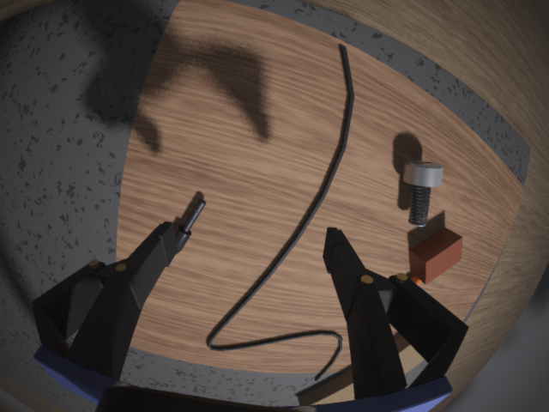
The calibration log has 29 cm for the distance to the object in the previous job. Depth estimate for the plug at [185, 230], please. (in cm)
18 cm.
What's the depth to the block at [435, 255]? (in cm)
20.4 cm.
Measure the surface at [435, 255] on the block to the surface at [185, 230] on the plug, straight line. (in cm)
24.2 cm.
